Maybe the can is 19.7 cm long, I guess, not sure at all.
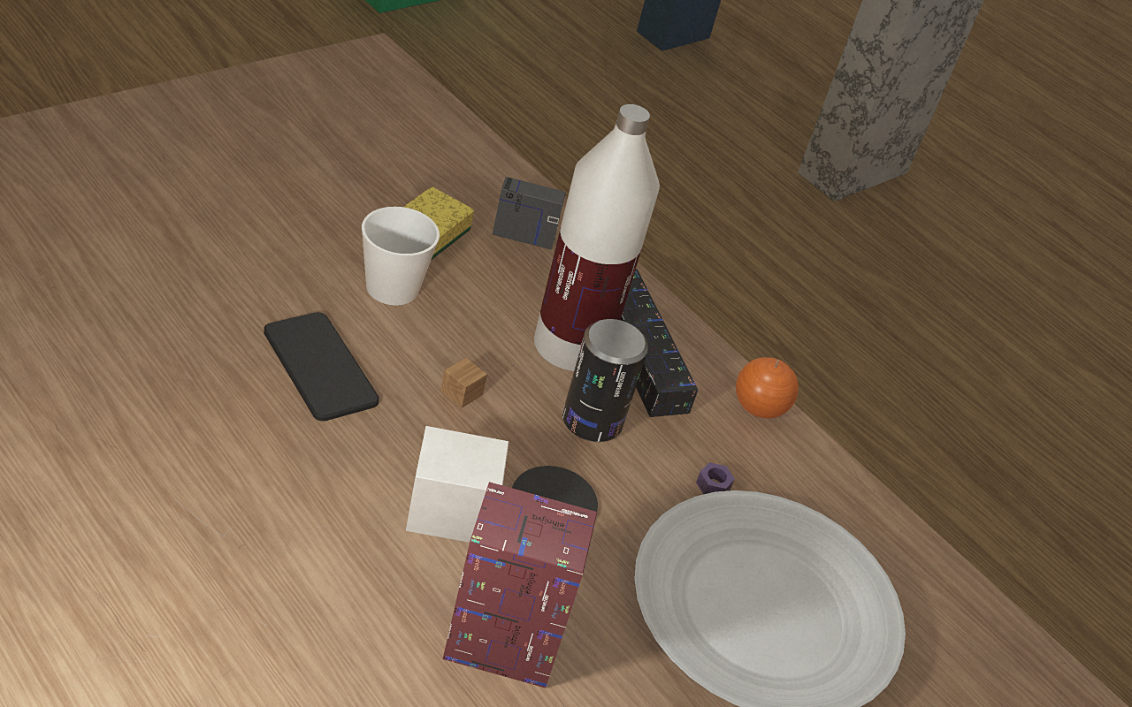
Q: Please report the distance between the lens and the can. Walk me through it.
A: True size ≈ 13.3 cm
Endpoints: (584, 439), (622, 320)
Size in the image = sqrt((622 - 584)^2 + (439 - 320)^2) = 125 px
Focal length ≈ 1370 px
Depth = focal length * true size / size in the image = 1370 * 13.3 / 125 = 145.8 cm
